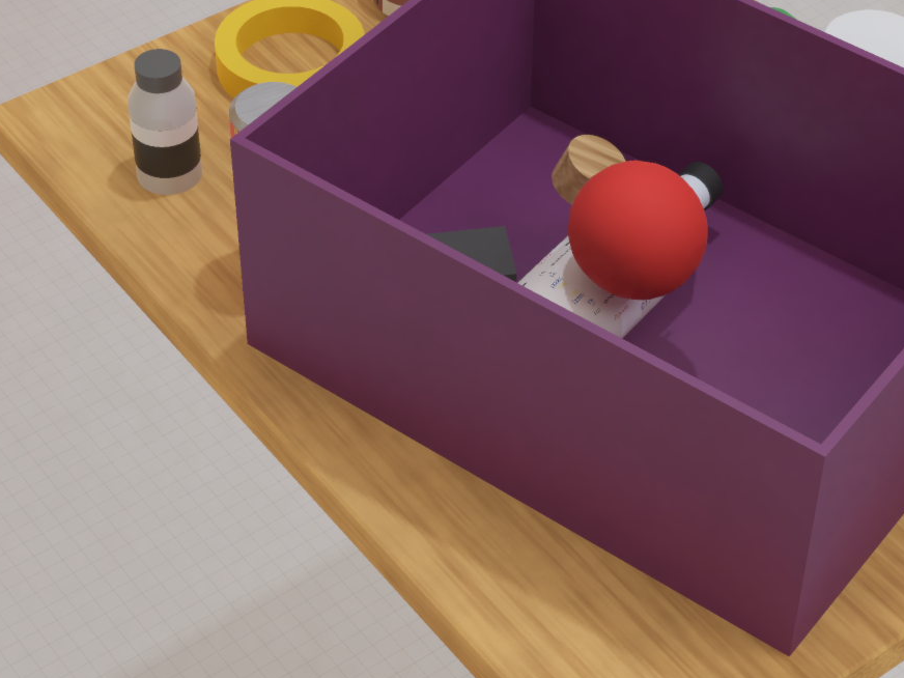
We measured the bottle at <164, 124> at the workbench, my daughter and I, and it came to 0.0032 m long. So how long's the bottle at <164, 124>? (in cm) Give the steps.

0.0032 m can't be right, so I'll go by the picture.
Depth ≈ 150.9 cm
Endpoints: (156, 48), (171, 194)
Span in the image = √((171 - 156)² + (194 - 48)²) = 147 px
Focal length ≈ 2290 px
Real span = depth · span in the image / focal length = 150.9 · 147 / 2290 = 9.7 cm
